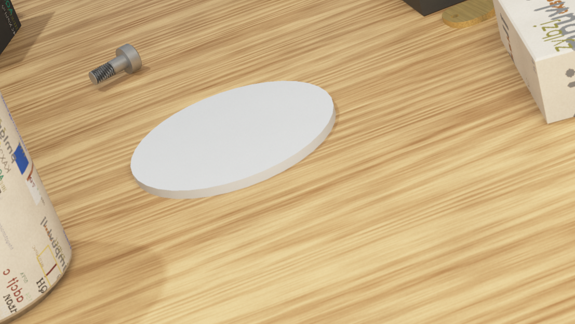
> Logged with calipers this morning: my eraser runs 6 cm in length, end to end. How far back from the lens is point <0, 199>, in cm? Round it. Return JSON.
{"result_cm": 37}
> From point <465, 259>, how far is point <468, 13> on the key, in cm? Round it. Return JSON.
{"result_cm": 19}
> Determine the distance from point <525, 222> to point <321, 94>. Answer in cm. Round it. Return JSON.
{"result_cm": 14}
